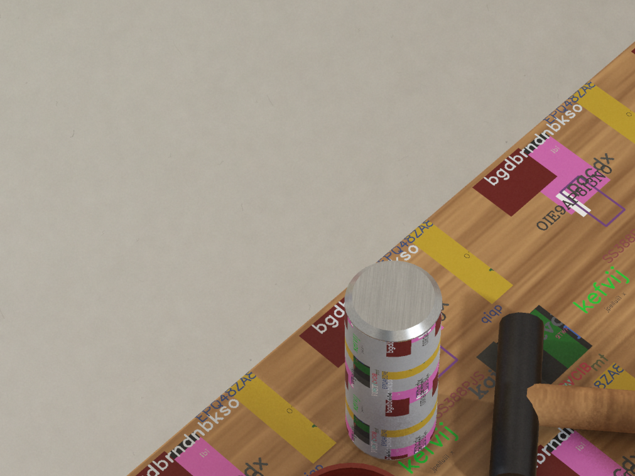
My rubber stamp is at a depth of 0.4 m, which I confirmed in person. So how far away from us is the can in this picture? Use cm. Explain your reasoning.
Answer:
True size ≈ 5.2 cm
Endpoints: (345, 360), (439, 360)
Size in pixels = 439 - 345 = 94 px
Focal length ≈ 2360 px
Depth = focal length * true size / size in pixels = 2360 * 5.2 / 94 = 130.6 cm
